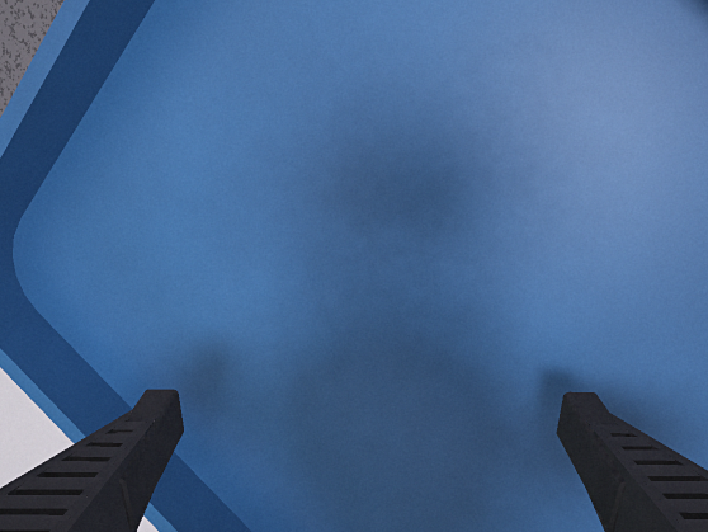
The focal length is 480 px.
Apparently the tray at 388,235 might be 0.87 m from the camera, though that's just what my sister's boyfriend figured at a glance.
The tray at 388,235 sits 0.129 m from the camera.
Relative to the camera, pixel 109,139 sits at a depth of 0.146 m.
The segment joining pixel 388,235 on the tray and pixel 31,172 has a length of 0.111 m.
